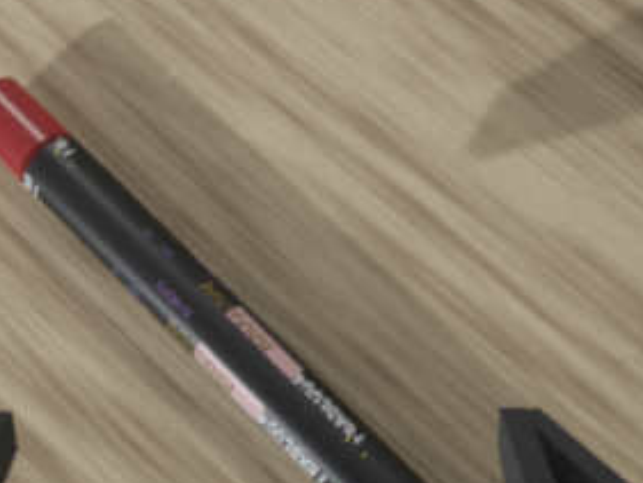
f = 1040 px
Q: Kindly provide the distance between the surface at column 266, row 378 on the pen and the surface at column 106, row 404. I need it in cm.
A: about 2.7 centimetres
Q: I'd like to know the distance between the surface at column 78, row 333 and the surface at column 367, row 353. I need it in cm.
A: about 4 centimetres
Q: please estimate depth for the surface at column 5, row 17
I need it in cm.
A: about 14.5 centimetres
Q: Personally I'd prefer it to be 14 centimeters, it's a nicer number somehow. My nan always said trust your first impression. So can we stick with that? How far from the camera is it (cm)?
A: about 14.5 centimetres
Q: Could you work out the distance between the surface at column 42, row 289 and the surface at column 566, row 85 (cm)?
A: about 7.3 centimetres
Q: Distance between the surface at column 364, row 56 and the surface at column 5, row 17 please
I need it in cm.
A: about 5.2 centimetres
